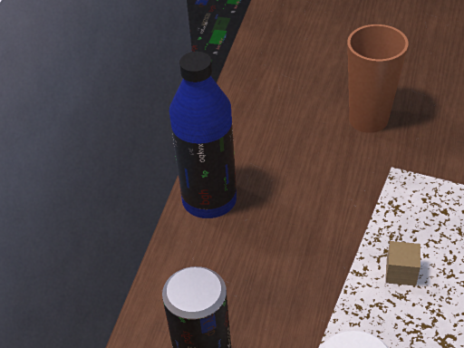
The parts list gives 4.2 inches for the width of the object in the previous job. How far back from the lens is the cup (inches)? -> 34 inches
